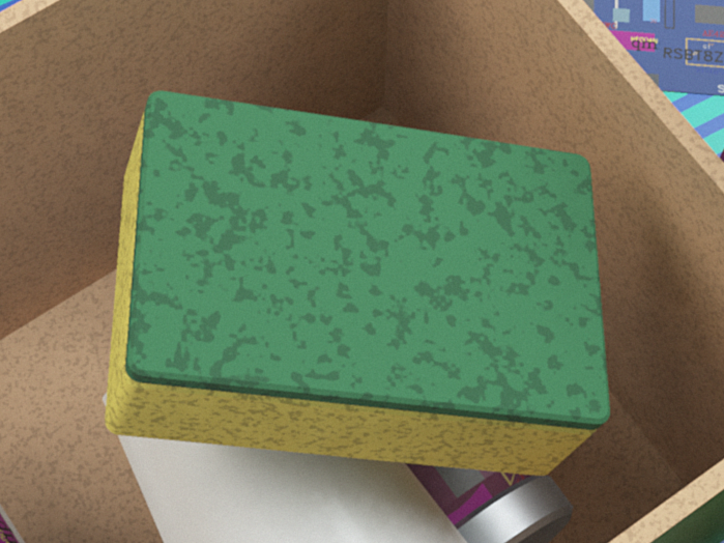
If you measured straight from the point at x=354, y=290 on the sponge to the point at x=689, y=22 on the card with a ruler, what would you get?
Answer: 11 inches
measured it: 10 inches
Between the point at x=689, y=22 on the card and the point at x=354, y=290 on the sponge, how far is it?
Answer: 10 inches
